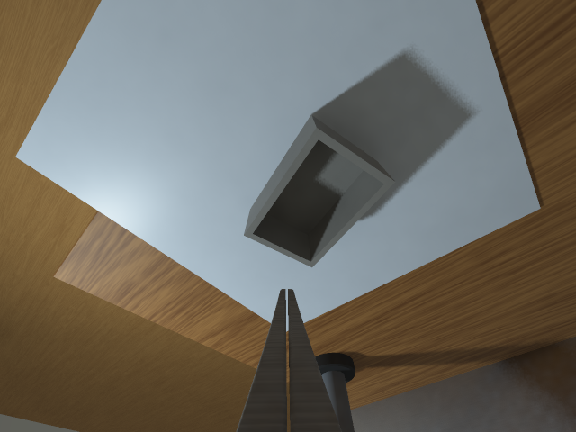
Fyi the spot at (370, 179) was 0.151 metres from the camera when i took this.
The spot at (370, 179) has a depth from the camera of 0.151 metres.
